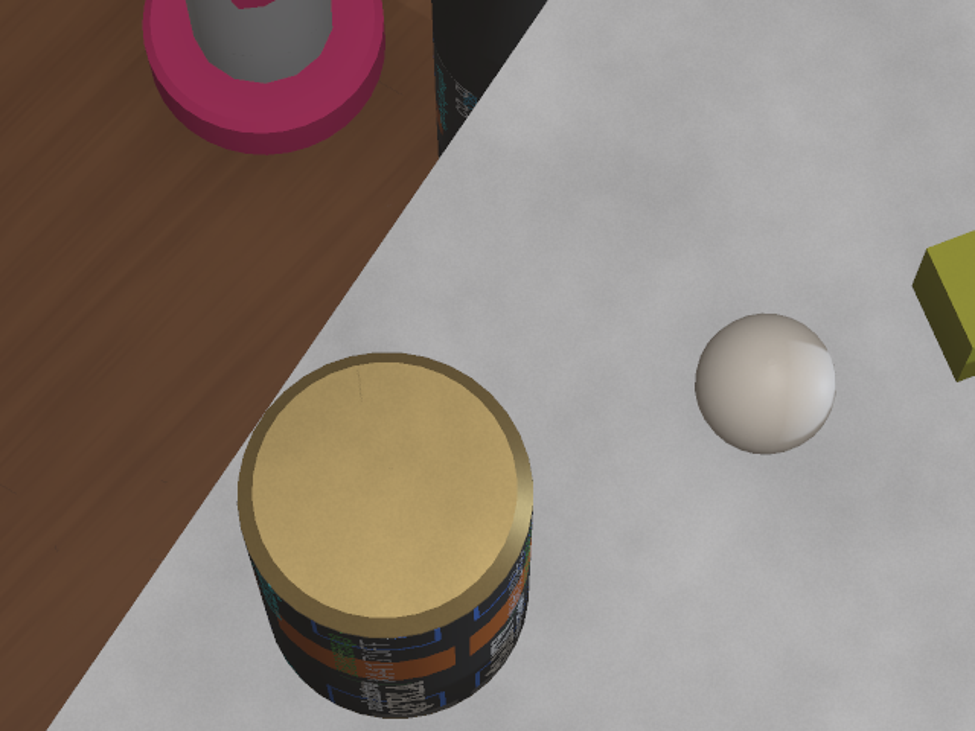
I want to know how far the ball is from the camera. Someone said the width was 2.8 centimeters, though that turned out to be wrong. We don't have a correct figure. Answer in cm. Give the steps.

Real size ≈ 3.9 cm
Endpoints: (695, 384), (835, 384)
Size in pixels = 835 - 695 = 140 px
Focal length ≈ 3050 px
Depth = focal length * real size / size in pixels = 3050 * 3.9 / 140 = 85.0 cm
